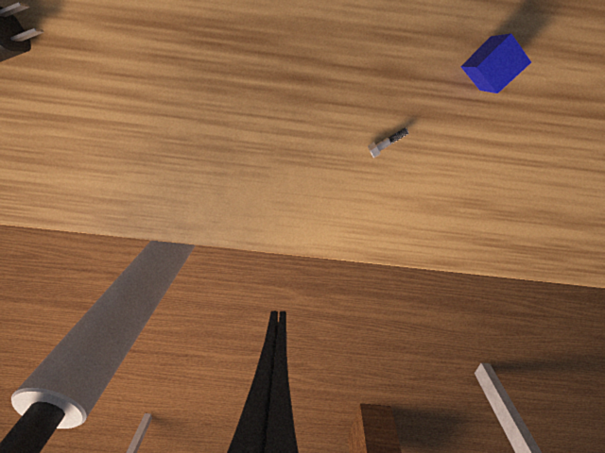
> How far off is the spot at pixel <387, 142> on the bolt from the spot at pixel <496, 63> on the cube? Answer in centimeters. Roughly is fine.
roughly 7 cm
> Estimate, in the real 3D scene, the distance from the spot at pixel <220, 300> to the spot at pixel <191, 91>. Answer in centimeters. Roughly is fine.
roughly 120 cm
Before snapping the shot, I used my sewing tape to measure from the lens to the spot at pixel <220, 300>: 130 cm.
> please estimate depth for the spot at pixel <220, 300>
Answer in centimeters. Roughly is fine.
130 cm
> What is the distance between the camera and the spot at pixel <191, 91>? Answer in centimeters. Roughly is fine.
roughly 20 cm
